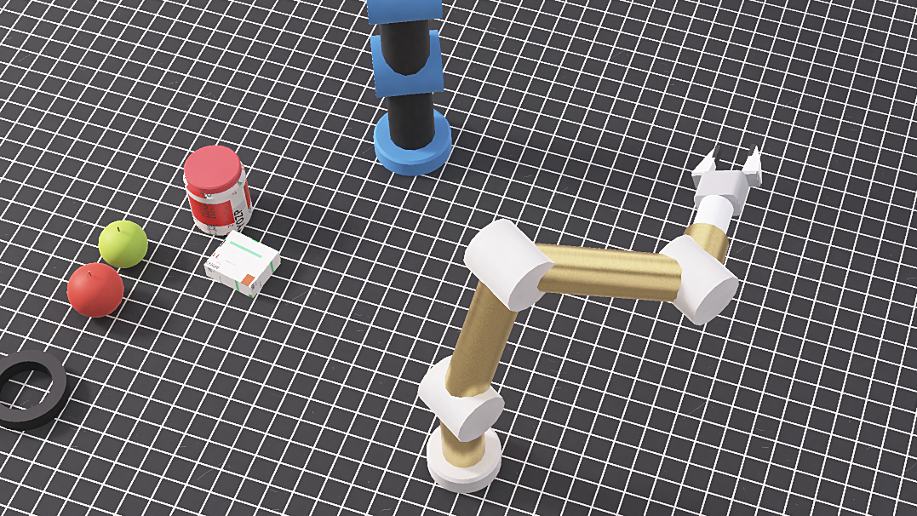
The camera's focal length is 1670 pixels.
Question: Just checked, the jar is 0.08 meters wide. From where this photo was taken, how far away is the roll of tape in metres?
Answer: 2.12 meters

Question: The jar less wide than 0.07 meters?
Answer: no

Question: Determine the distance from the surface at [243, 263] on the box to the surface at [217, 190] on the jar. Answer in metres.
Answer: 0.1 meters

